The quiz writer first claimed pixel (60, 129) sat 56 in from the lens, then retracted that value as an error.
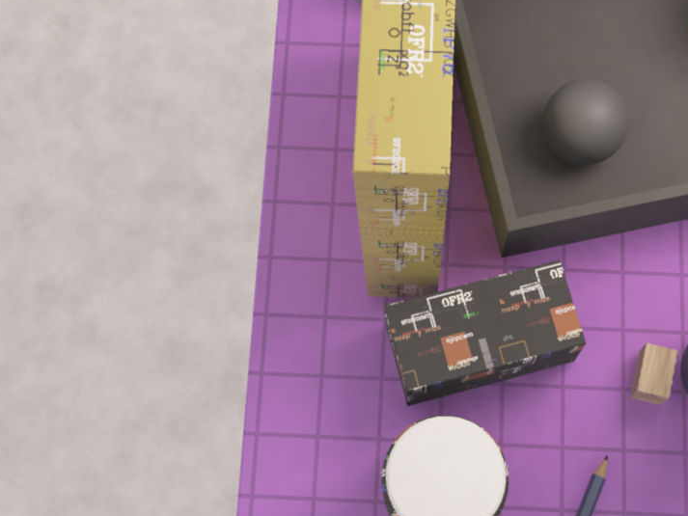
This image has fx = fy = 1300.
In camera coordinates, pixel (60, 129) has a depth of 81.2 in.
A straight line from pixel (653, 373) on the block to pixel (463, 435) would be 6.6 in long.
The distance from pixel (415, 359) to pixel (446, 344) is 1 in.
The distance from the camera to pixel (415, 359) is 36.5 in.
